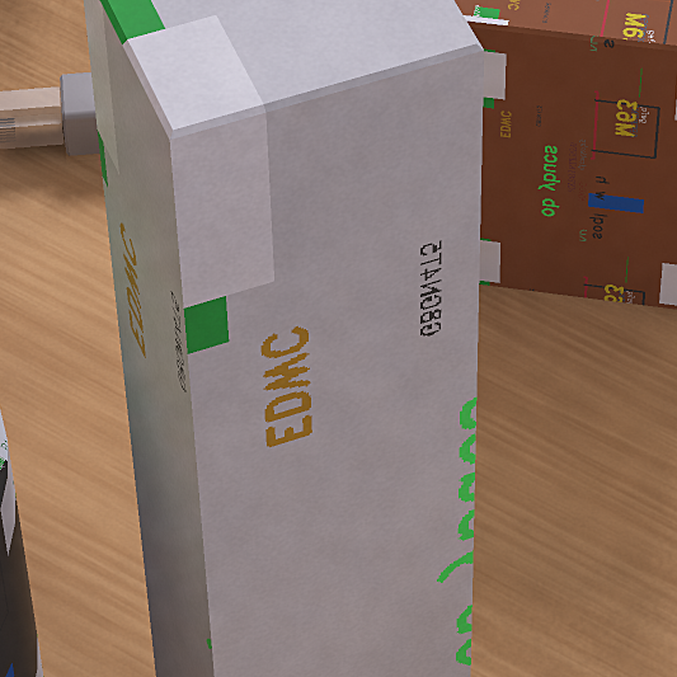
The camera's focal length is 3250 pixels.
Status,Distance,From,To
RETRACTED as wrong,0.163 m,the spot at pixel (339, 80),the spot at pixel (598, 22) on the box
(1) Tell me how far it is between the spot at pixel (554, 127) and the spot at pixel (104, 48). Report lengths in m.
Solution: Around 0.223 m
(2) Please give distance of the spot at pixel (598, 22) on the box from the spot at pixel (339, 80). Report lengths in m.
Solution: Around 0.219 m
